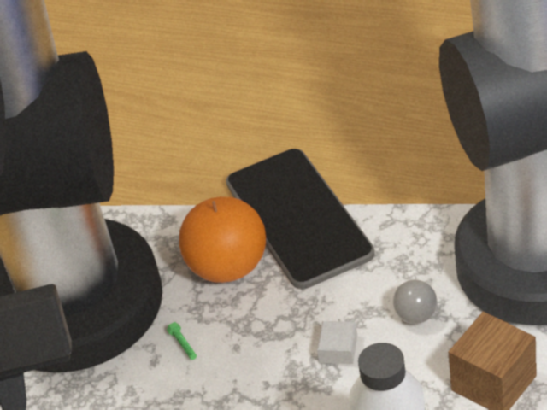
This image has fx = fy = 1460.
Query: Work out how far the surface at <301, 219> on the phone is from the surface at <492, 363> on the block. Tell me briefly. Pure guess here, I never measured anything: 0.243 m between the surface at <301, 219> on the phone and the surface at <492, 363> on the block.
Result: That's roughly 0.246 m.
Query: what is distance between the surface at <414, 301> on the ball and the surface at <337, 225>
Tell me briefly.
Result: They're about 0.126 m apart.
